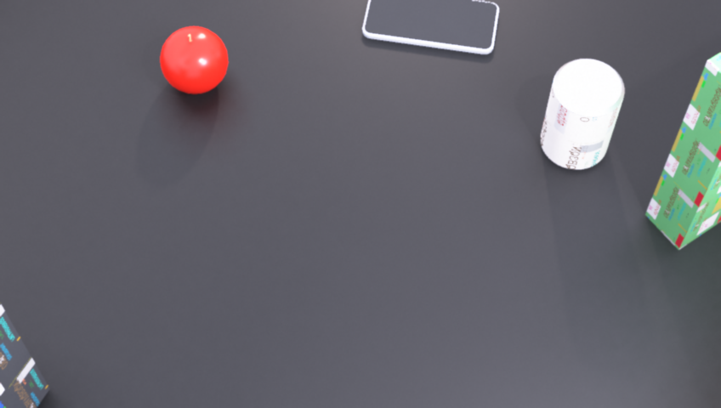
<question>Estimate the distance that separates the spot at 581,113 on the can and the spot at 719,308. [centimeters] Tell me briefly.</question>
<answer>Somewhere around 24.7 cm.</answer>
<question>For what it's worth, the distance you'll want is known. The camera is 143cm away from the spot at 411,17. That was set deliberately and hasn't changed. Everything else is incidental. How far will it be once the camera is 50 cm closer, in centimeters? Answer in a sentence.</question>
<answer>Going by the figure you gave, it's 93 cm.</answer>
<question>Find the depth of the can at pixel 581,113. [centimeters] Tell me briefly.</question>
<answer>124 cm.</answer>
